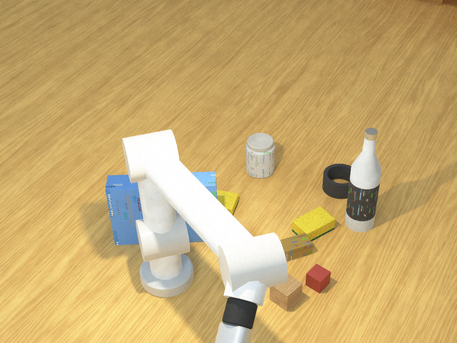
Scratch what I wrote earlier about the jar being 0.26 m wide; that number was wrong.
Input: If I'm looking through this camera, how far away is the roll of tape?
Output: The camera is 1.91 m from the roll of tape.
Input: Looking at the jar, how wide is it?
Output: My estimate is 0.08 m.
